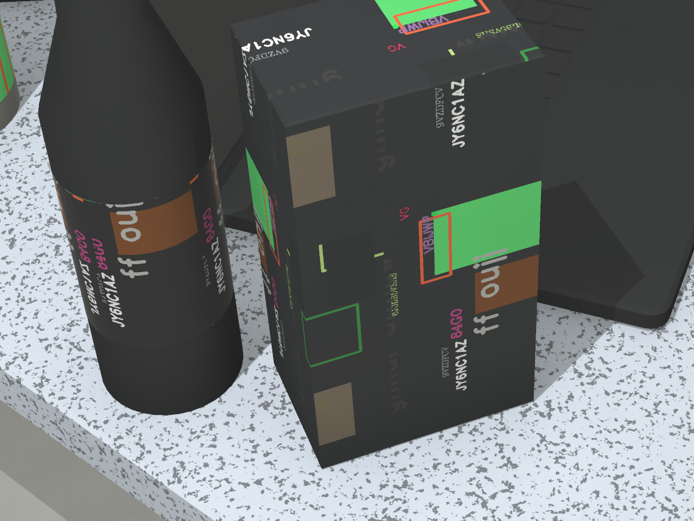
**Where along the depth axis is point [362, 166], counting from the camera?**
approximately 53 centimetres

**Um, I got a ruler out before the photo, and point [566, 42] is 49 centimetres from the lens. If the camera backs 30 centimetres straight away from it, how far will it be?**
79 centimetres

